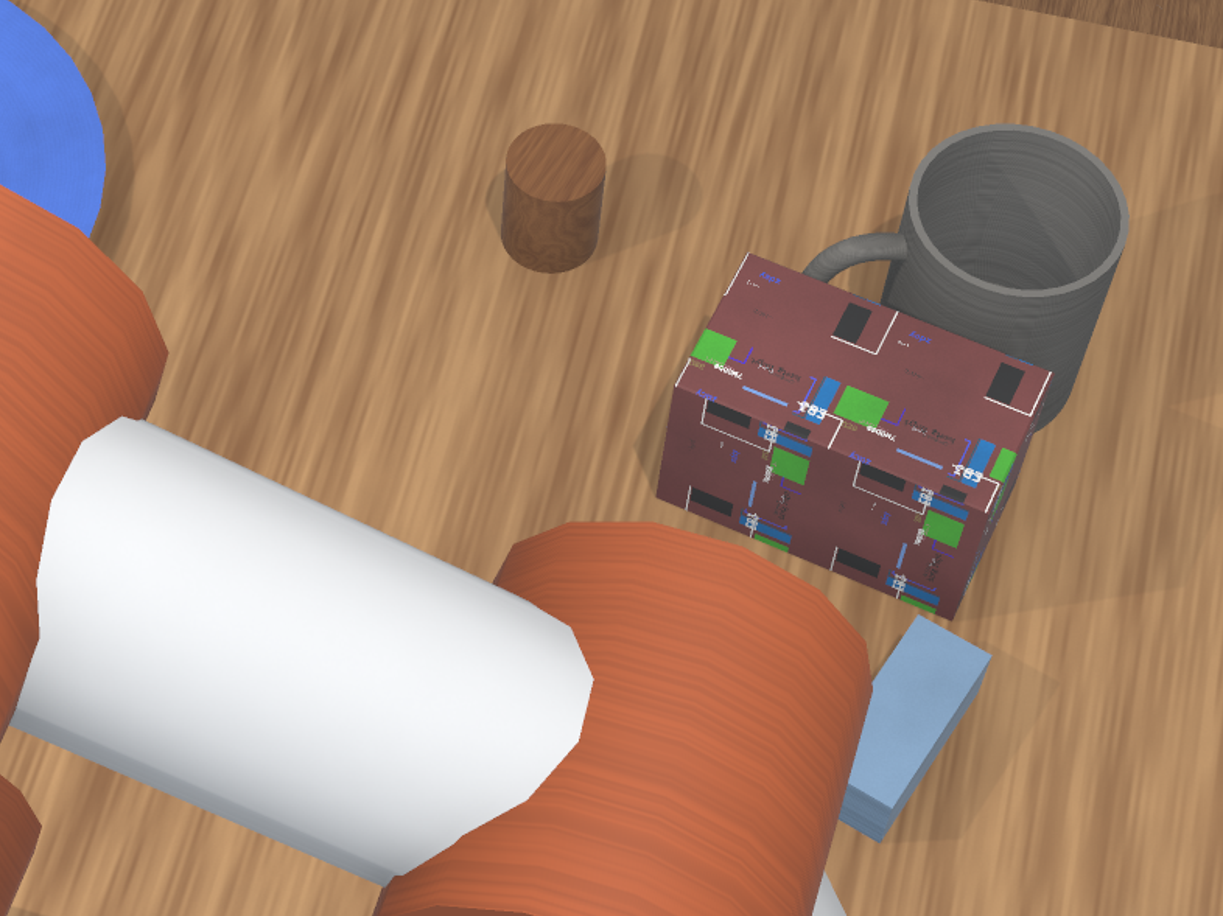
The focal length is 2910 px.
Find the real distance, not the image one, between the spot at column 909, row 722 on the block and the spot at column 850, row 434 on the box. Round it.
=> 10 cm
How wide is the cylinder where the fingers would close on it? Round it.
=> 4 cm
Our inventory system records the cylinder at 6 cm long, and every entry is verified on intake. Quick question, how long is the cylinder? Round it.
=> 6 cm
